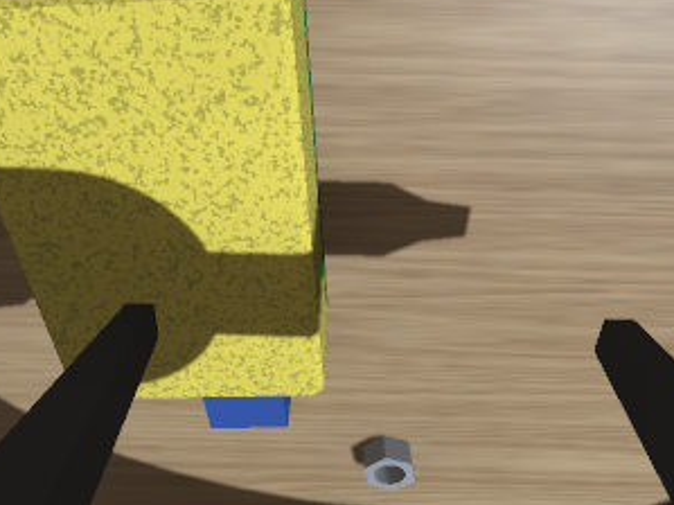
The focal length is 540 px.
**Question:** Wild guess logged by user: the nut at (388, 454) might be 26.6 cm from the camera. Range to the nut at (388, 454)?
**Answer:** Approximately 22.9 cm.

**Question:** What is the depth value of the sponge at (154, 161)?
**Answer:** The depth is 11.7 cm.

